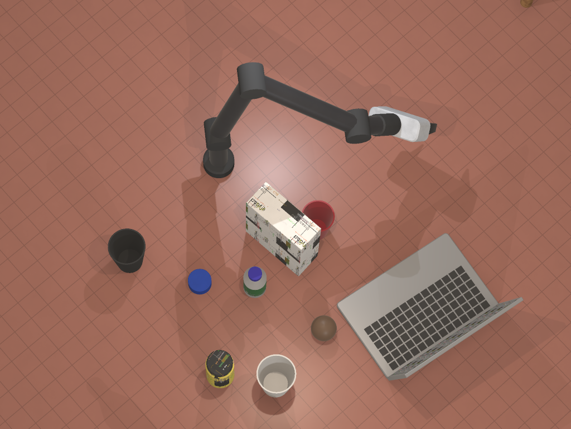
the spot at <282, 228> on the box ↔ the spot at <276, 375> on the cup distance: 1 ft
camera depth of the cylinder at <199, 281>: 13 ft
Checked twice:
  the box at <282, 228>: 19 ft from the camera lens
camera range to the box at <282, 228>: 19 ft
